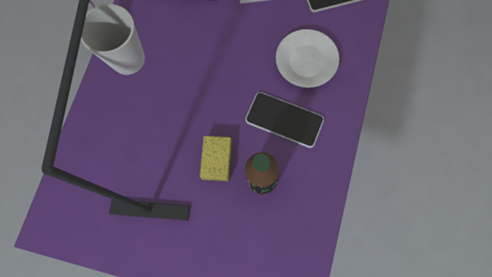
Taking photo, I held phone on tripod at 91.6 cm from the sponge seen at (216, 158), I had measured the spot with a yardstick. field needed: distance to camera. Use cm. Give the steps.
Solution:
Depth = 91.6 cm (as stated)
So the depth is 91.6 cm.
